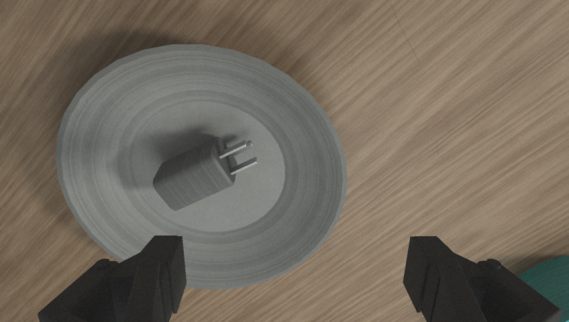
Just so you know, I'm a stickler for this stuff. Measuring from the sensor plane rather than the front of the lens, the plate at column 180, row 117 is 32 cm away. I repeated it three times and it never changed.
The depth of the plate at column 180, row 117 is 32 cm.
